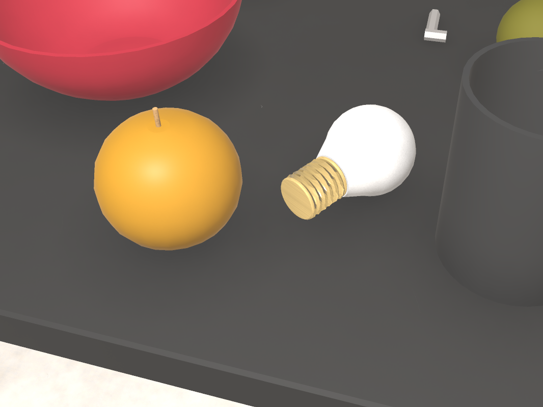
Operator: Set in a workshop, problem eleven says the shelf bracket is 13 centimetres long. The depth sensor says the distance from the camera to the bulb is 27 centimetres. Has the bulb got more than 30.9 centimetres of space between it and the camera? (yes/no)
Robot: no
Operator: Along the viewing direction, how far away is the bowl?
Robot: 38.8 centimetres
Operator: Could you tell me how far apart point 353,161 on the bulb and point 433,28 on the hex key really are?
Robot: 15.7 centimetres
